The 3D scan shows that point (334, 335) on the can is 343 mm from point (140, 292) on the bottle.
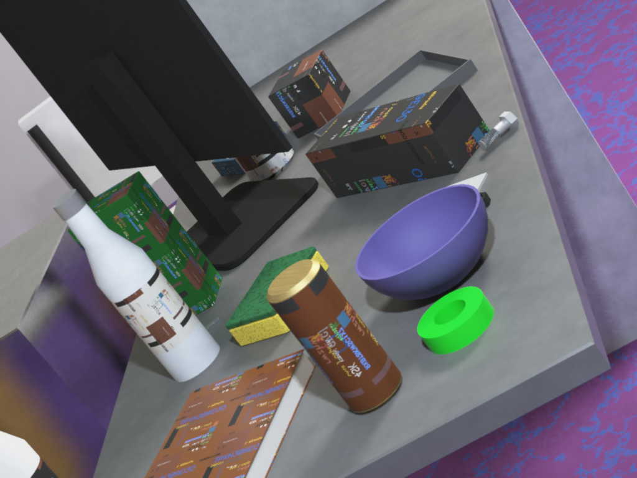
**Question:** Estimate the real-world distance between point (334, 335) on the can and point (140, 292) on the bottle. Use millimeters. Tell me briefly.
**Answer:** 343 mm

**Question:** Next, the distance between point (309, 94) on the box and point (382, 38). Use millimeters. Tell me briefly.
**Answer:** 255 mm

